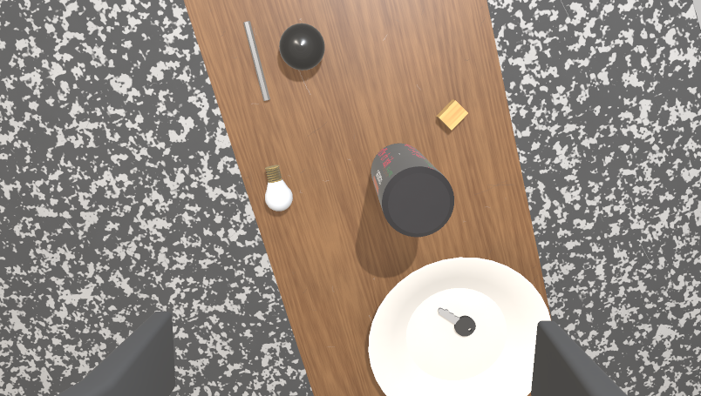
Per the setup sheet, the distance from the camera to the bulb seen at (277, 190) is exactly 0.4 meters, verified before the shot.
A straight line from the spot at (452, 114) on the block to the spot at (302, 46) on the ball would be 0.122 meters long.
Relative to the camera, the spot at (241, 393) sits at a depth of 0.461 meters.
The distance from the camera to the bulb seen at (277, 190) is 0.4 meters.
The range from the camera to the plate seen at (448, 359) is 0.454 meters.
